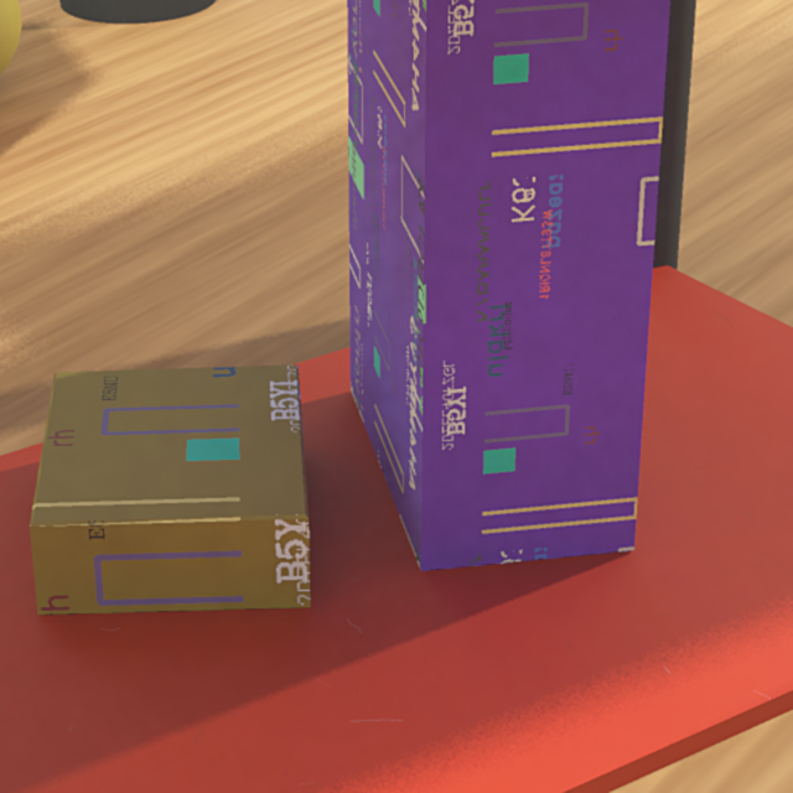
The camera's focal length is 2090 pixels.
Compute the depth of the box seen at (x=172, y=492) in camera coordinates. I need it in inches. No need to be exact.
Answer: approx. 21 in
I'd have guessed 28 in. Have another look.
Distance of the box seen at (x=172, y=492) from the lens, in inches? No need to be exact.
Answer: approx. 21 in
